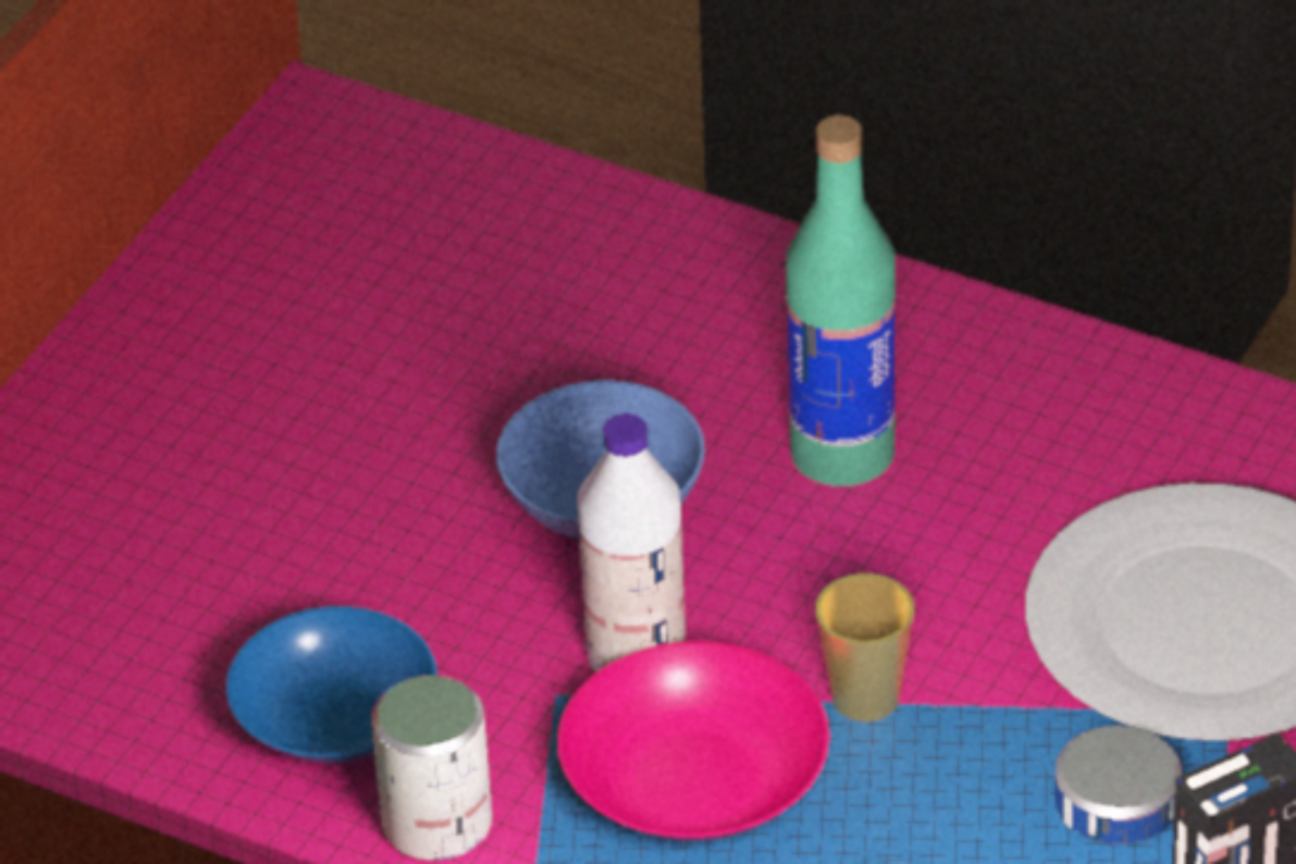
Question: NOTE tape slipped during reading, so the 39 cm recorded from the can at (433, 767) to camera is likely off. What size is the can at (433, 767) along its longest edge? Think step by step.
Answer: Distance ≈ 373.0 cm
Edges: (424, 676), (439, 857)
Size in the image = sqrt((439 - 424)^2 + (857 - 676)^2) = 182 px
Focal length ≈ 5580 px
Physical size = distance * size in the image / focal length = 373.0 * 182 / 5580 = 12.2 cm
